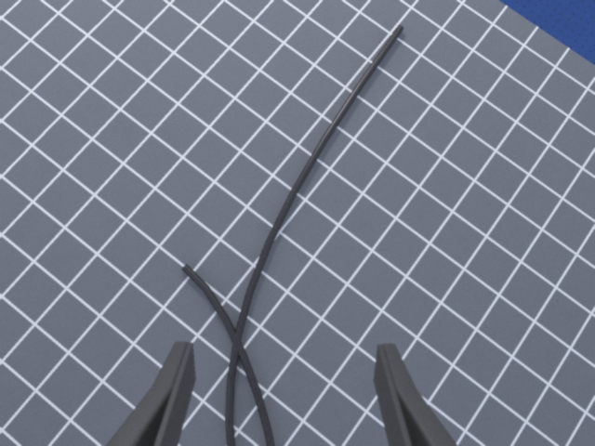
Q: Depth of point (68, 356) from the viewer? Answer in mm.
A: 235mm
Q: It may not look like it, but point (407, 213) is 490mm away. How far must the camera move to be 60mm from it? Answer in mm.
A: 430mm
